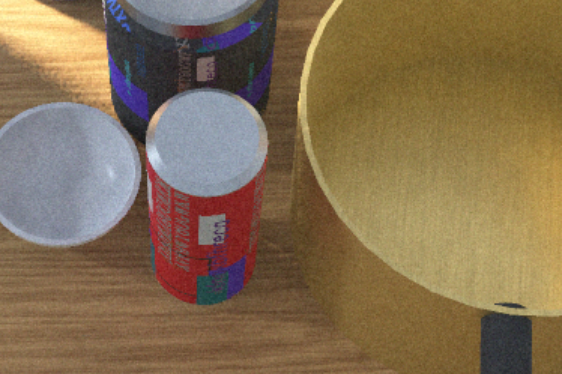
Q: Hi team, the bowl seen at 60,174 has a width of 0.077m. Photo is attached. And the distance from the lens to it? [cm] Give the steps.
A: Physical size = 7.7 cm, as given
Edges: (8, 227), (114, 121)
Size in pixels = sqrt((114 - 8)^2 + (227 - 121)^2) = 150 px
Focal length: about 1510 px
Depth = focal length * physical size / size in pixels = 1510 * 7.7 / 150 = 77.5 cm
